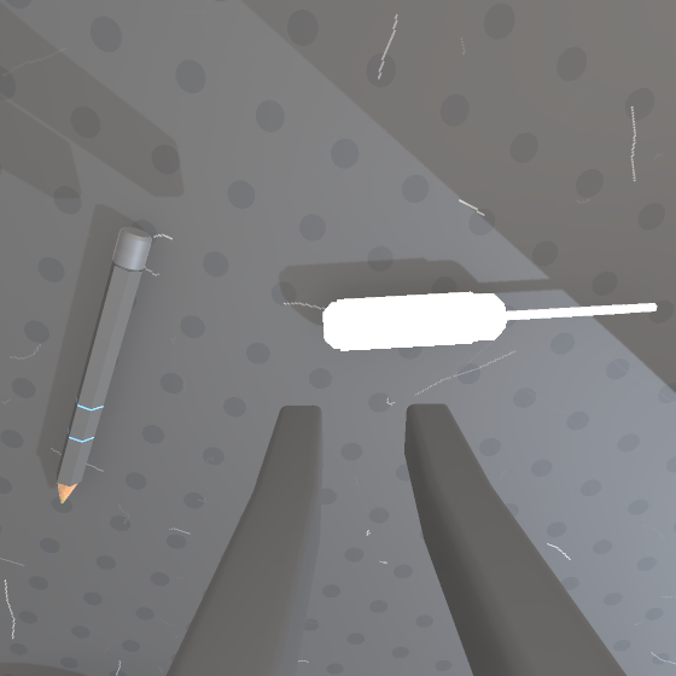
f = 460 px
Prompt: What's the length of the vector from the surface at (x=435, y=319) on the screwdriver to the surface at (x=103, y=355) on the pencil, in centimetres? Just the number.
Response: 11.1

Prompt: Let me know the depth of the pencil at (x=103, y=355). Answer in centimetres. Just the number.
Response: 15.6

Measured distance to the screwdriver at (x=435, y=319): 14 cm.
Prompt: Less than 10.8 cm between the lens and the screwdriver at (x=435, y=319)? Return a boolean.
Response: False

